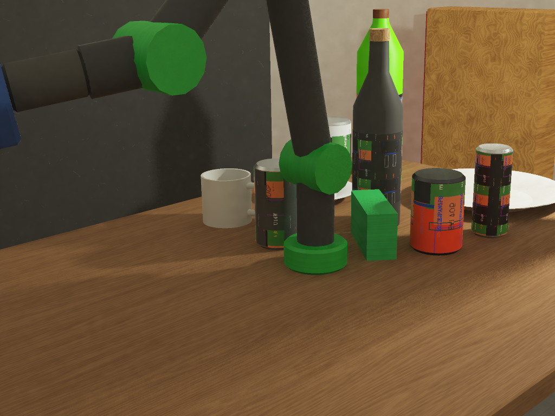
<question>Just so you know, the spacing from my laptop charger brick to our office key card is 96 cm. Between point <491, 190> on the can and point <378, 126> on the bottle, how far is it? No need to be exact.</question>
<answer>Around 19 cm.</answer>
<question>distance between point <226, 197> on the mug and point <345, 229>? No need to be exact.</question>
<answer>Around 19 cm.</answer>
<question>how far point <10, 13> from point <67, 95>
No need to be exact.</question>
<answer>Around 80 cm.</answer>
